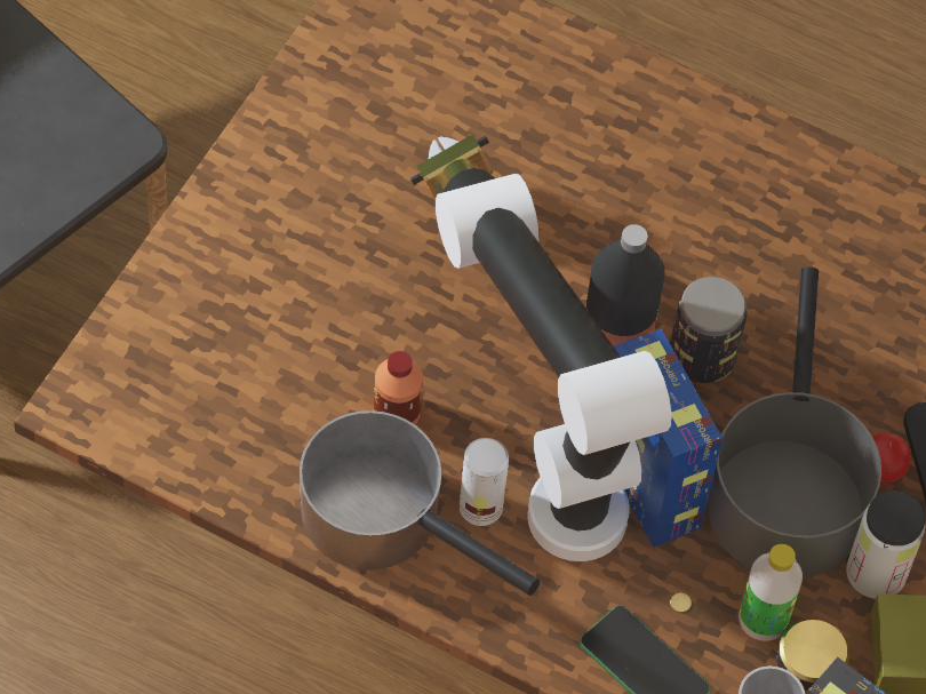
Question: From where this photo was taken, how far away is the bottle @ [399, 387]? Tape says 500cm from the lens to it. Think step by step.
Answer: Depth ~ 500.0 cm (from the question)
So the depth is 500.0 cm.
